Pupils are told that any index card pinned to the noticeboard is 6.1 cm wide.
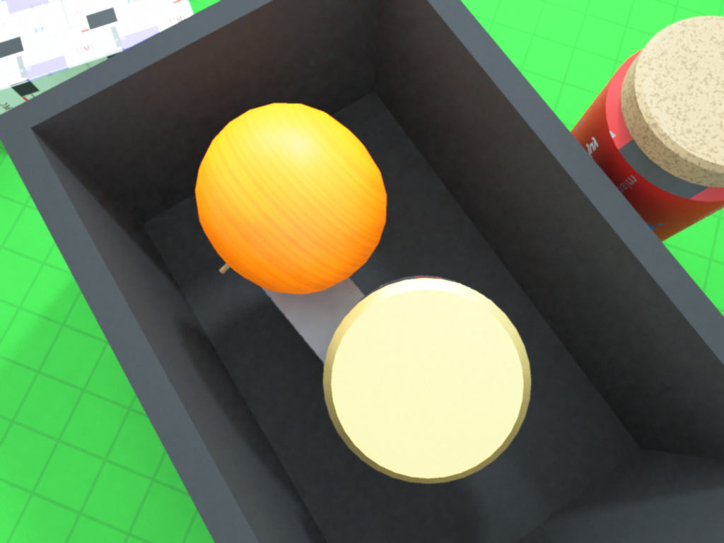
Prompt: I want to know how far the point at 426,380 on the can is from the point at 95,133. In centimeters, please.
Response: 18.6

